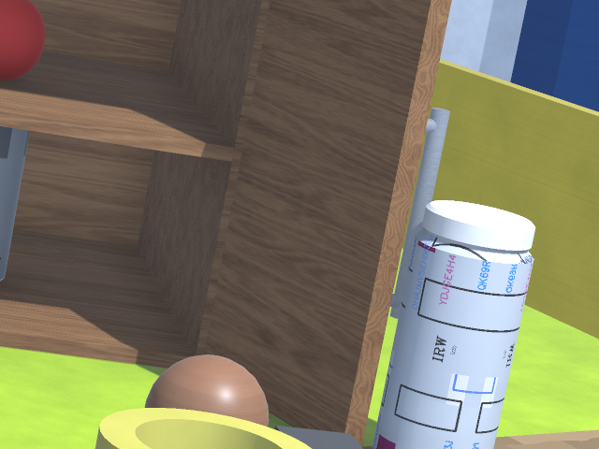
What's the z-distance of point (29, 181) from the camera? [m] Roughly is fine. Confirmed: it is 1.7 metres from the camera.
1.7 metres

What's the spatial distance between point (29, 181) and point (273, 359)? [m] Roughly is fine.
approx. 0.4 metres

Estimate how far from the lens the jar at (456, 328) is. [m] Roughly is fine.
approx. 1.3 metres

